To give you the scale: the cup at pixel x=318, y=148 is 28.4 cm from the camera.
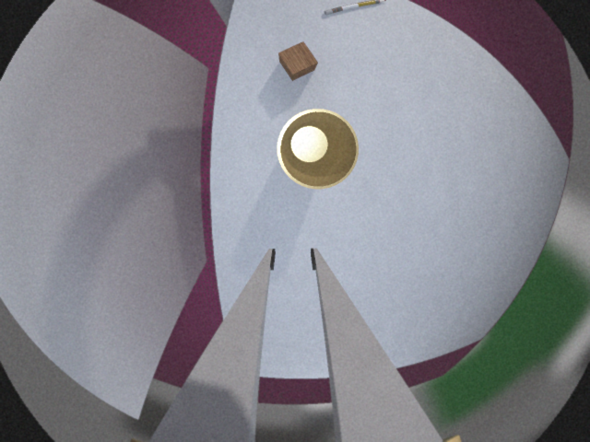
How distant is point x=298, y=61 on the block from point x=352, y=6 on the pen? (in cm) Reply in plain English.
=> 15.7 cm
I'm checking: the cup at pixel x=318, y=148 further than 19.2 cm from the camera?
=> yes
